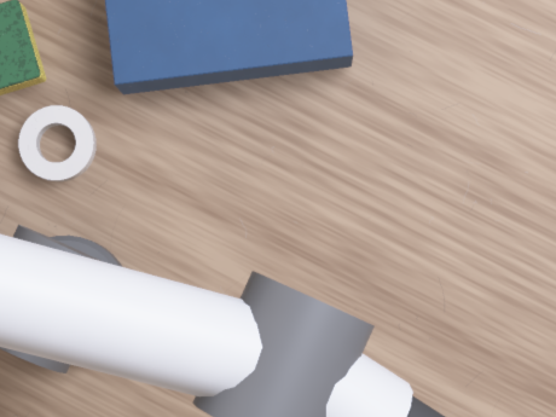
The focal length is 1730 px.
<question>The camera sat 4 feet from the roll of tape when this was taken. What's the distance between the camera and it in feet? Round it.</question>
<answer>4</answer>
